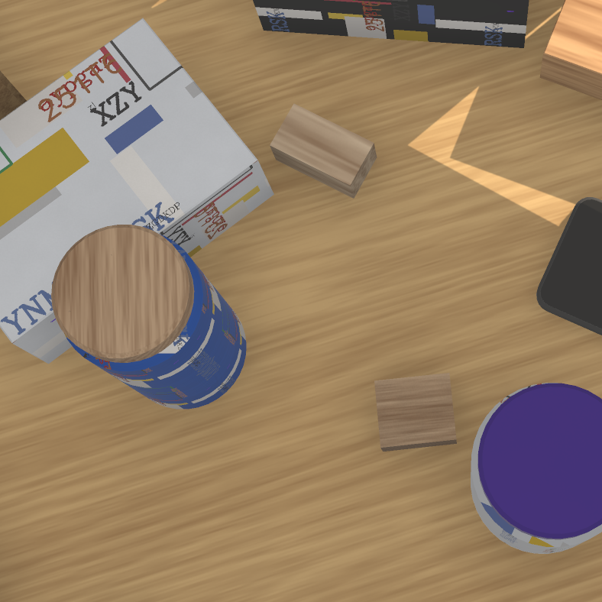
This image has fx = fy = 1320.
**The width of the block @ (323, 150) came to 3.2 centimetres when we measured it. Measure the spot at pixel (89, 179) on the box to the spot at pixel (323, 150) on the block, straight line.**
12.6 centimetres

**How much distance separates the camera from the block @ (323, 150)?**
72.7 centimetres

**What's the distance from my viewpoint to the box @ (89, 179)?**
68.4 centimetres

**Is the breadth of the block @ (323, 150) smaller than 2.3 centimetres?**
no

